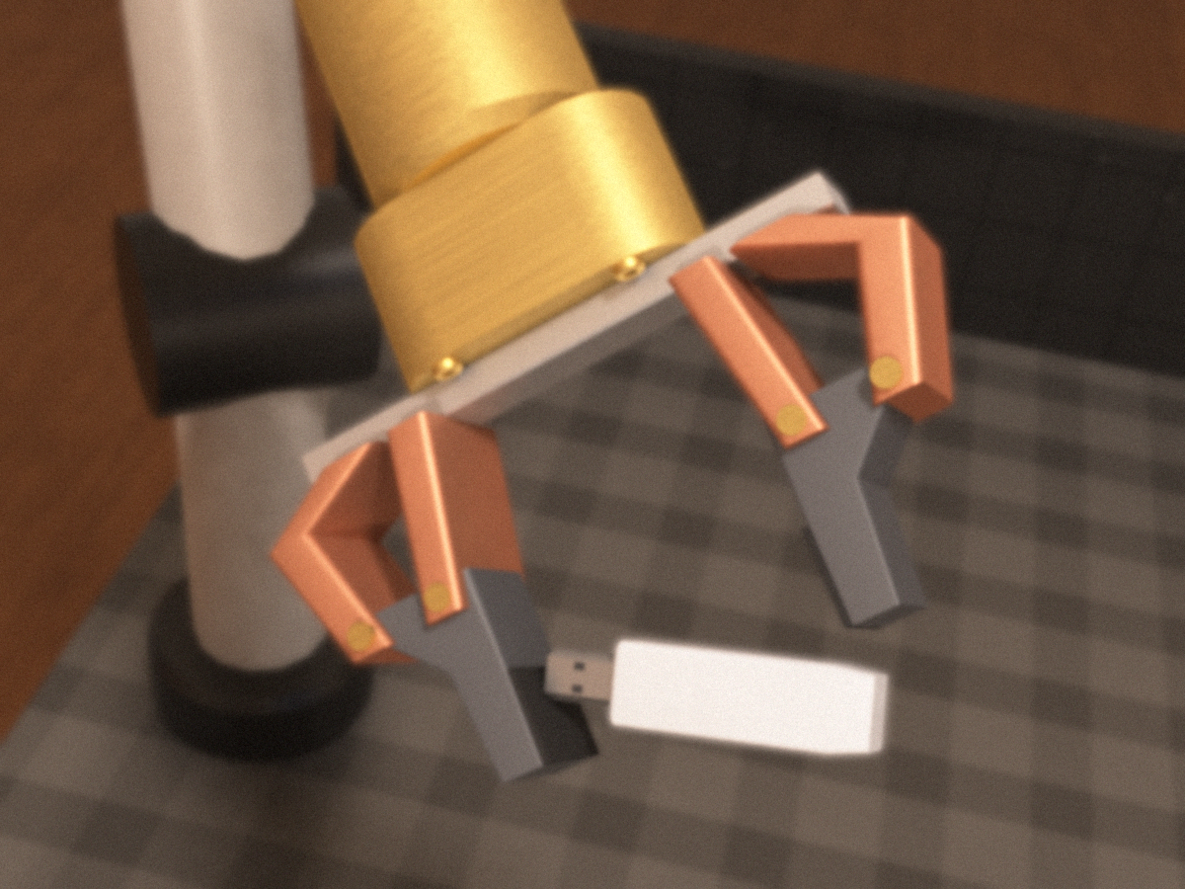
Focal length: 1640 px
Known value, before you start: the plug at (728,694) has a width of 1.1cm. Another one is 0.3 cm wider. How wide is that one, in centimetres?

It works out to 1.4 cm.

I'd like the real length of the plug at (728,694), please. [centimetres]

The span of the plug at (728,694) along its longest direction is 4.4 cm.

